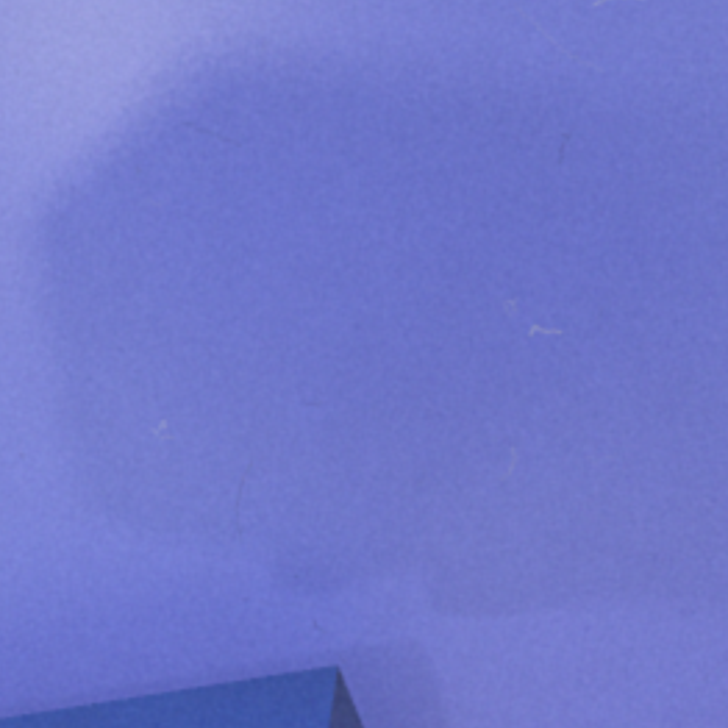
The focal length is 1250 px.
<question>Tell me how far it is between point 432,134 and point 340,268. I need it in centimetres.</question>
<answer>1.9 cm</answer>
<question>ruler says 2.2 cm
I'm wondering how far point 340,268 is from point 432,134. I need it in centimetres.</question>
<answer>2.2 cm</answer>
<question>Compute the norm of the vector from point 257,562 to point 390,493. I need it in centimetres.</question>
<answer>2.6 cm</answer>
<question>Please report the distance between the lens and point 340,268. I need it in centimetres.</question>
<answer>17.5 cm</answer>
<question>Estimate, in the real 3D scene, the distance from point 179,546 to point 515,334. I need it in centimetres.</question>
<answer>6.5 cm</answer>
